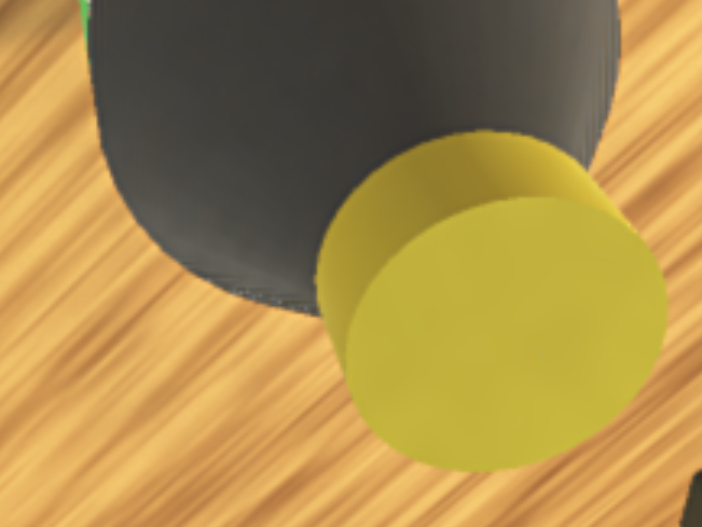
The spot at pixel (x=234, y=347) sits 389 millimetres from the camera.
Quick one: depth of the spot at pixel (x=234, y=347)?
389 millimetres.

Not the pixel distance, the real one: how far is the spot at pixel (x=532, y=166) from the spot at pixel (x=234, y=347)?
Around 259 millimetres.

